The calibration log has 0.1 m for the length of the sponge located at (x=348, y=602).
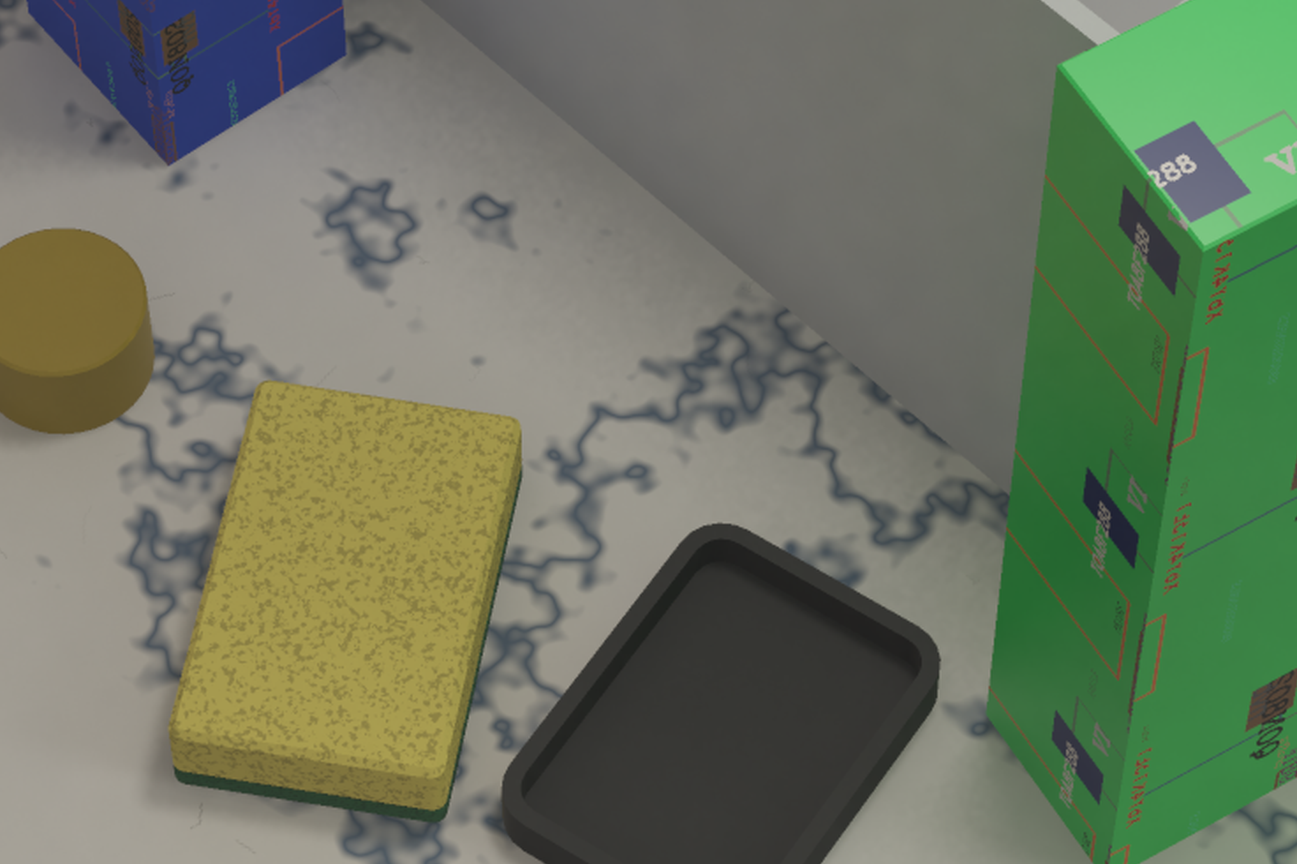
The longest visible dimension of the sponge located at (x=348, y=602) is 0.1 m.
